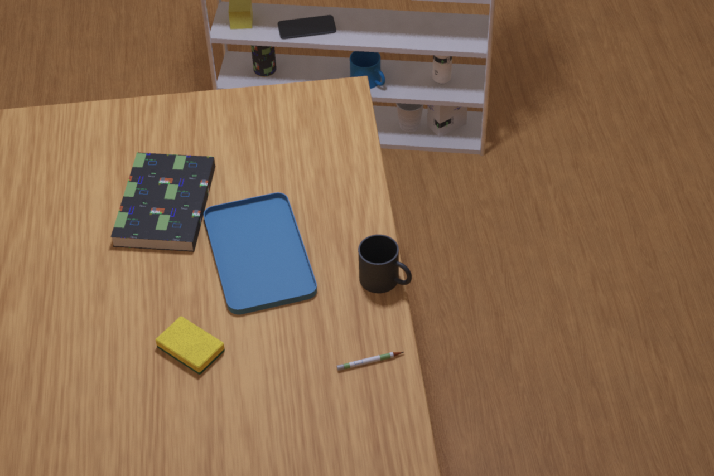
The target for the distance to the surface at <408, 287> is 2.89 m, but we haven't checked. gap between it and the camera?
3.36 m
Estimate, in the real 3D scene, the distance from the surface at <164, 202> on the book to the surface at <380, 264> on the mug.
0.51 m
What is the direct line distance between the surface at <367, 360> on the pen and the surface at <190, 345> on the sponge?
0.34 m
